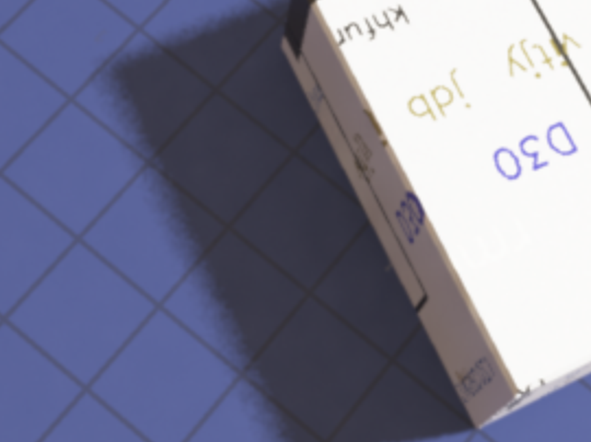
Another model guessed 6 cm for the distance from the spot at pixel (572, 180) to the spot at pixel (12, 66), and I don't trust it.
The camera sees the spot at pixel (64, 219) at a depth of 23 cm.
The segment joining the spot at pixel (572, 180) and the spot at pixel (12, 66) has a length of 9 cm.
